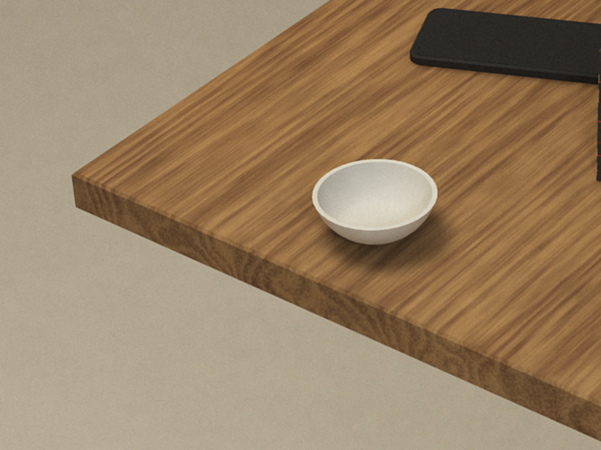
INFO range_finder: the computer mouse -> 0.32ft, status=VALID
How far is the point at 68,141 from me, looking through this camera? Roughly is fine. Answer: I'd say 10ft.
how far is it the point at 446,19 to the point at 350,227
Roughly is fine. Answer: Somewhere around 1ft.
